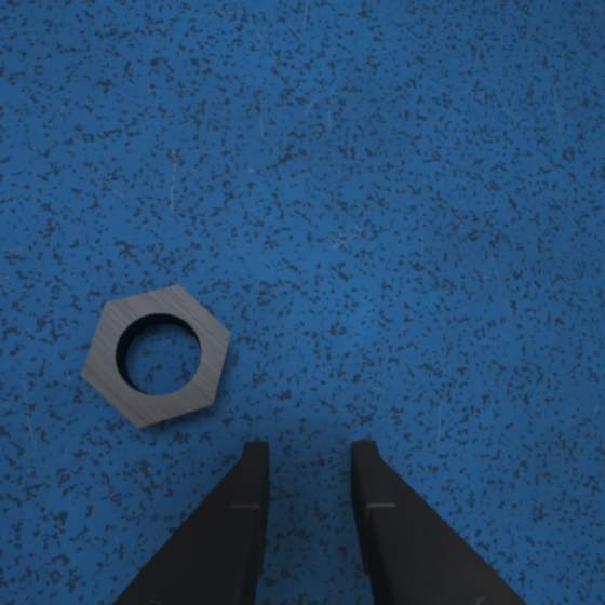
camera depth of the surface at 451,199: 0.164 m
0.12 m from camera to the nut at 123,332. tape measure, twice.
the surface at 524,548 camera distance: 0.148 m
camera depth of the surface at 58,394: 0.129 m
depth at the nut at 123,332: 0.12 m
